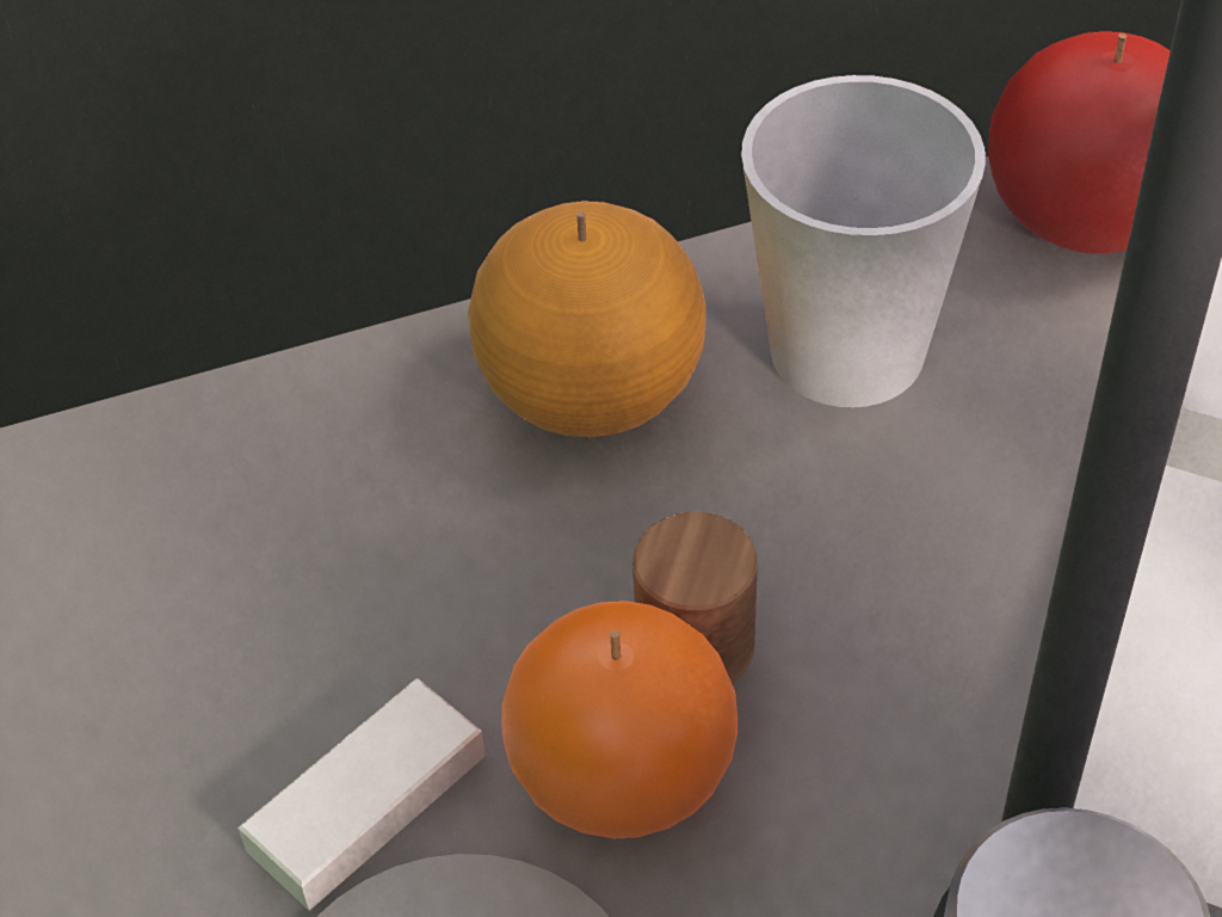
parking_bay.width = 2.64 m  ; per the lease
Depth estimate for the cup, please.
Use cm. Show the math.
Real size ≈ 6.6 cm
Opposite edges: (749, 206), (952, 270)
Apparent size = √((952 - 749)² + (270 - 206)²) = 213 px
Focal length ≈ 2000 px
Depth = focal length · real size / apparent size = 2000 · 6.6 / 213 = 62.0 cm
